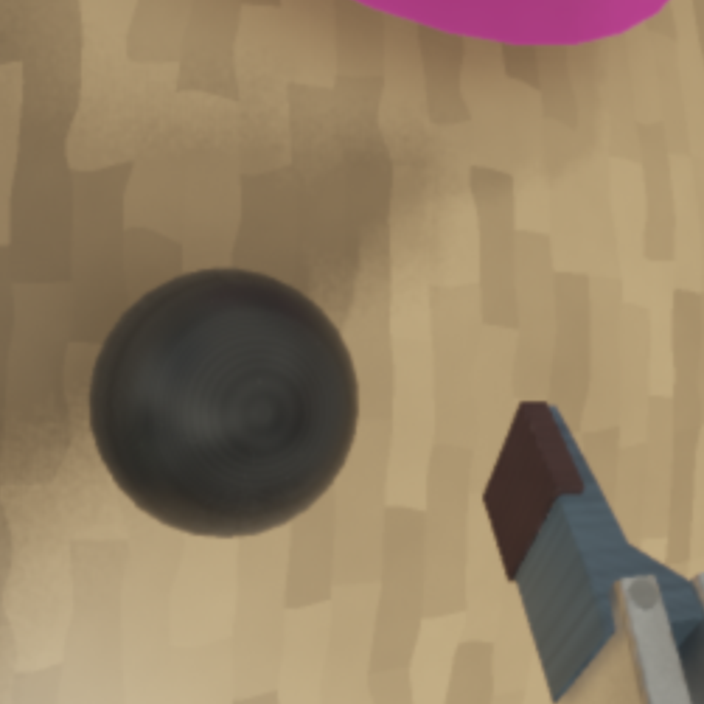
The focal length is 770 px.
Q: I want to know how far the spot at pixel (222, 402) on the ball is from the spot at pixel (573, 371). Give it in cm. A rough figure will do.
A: ~14 centimetres
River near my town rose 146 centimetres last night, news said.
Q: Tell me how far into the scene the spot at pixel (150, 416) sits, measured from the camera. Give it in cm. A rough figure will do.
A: ~13 centimetres
